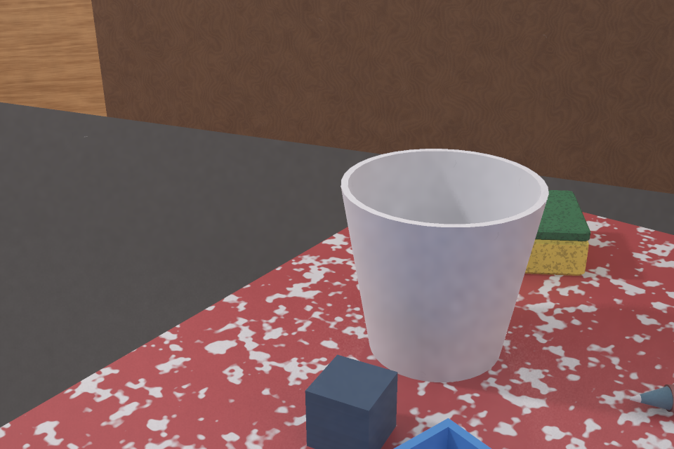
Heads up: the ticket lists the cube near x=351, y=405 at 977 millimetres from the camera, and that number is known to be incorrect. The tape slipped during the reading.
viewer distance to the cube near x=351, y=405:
290 millimetres
